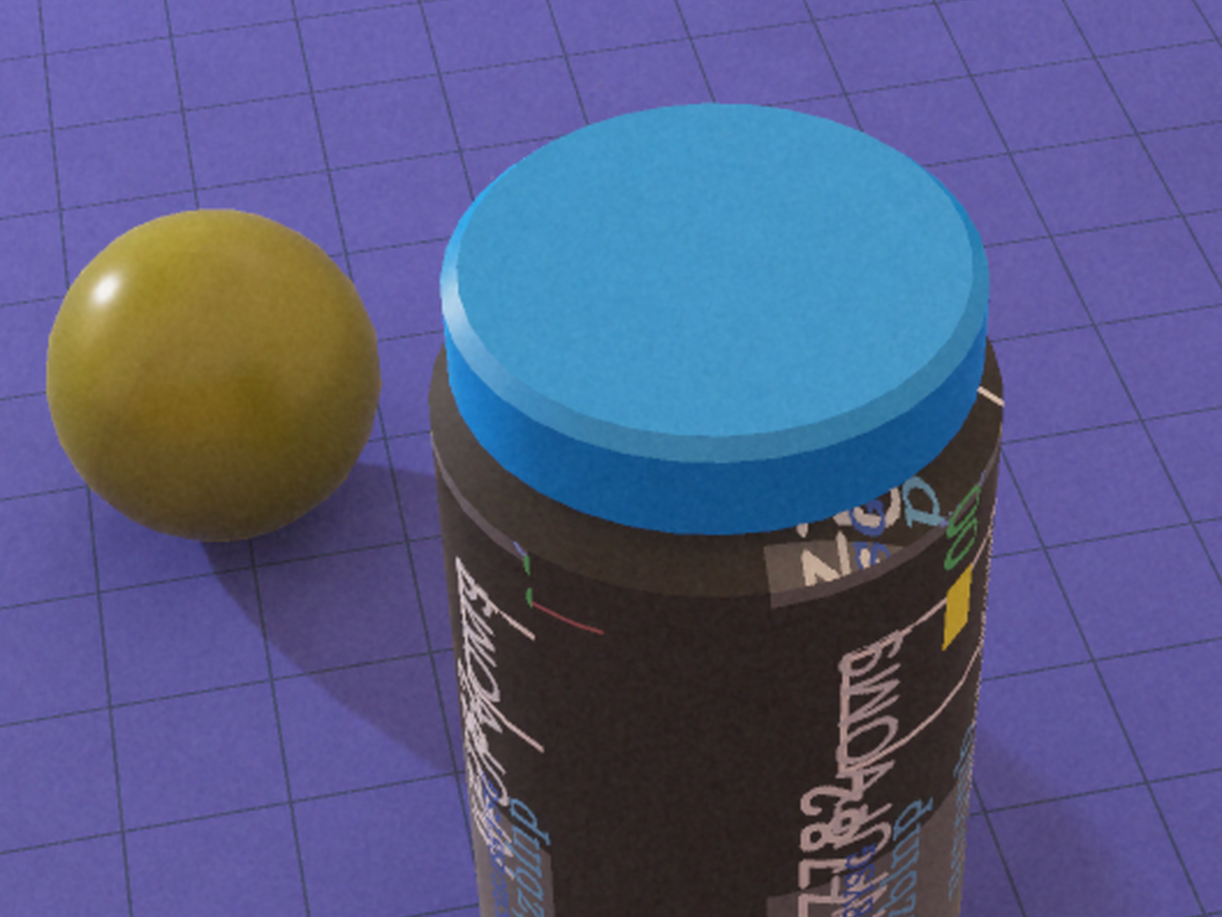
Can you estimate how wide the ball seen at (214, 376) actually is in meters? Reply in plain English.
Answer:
Just about 0.055 metres.
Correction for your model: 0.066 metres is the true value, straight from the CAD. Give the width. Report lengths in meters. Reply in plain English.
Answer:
The answer is 0.066 metres.
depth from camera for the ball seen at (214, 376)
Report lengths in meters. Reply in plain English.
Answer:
0.559 metres from the camera.
